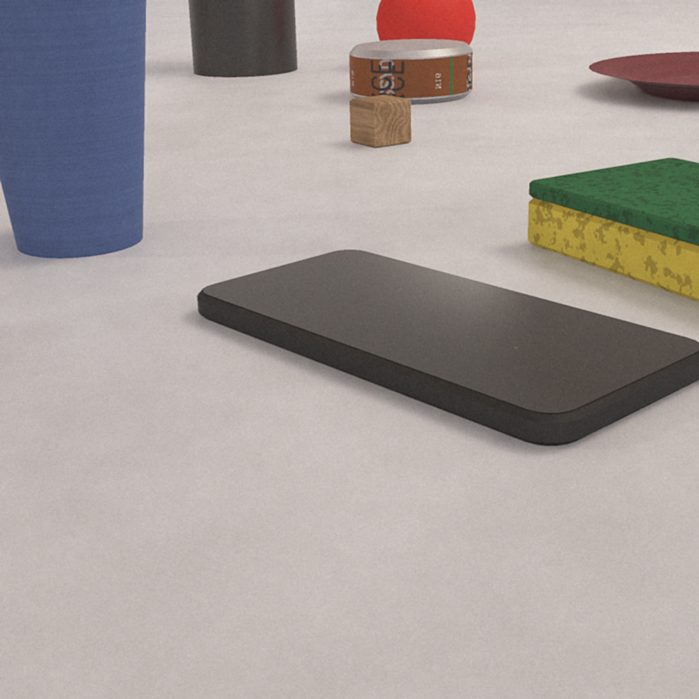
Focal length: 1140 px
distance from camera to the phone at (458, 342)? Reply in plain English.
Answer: 30.7 cm, roughly.
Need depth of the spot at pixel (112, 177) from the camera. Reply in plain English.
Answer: About 42.1 cm.
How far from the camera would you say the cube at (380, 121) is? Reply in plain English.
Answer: It's roughly 61.1 cm from the lens.
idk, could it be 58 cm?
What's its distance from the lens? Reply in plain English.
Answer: 61.1 cm from the camera.
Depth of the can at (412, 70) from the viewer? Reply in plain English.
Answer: Around 74.5 cm.
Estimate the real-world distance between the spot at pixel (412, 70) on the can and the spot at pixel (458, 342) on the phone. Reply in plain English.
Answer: They're about 47.5 cm apart.
